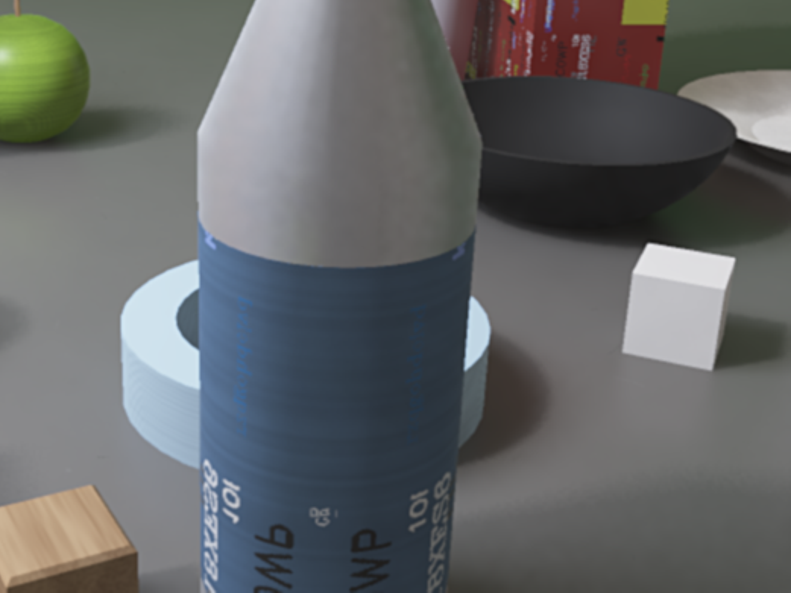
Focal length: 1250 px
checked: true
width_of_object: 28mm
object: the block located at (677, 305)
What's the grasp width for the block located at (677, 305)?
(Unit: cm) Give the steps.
Physical size ≈ 2.8 cm (from the question)
There's nothing to calculate: the width is 2.8 cm.
